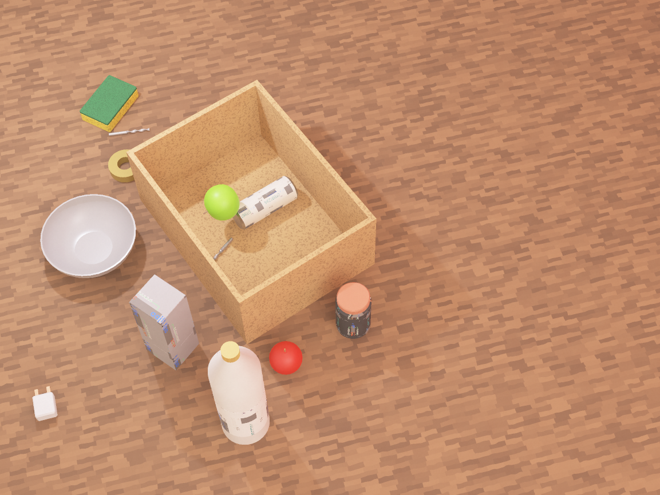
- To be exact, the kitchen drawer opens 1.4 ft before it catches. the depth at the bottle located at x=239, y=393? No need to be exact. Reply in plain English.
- 6 ft, roughly.
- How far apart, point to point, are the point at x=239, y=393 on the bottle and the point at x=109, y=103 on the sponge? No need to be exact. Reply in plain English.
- The distance is about 3 ft.
